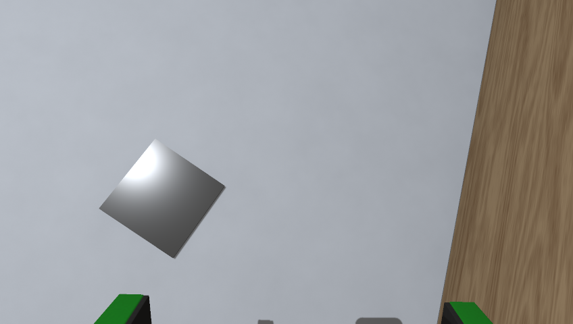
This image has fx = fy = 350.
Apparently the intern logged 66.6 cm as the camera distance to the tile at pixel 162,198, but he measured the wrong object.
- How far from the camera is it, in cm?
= 33.2
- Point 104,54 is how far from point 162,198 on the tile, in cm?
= 15.9
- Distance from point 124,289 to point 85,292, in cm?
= 3.3
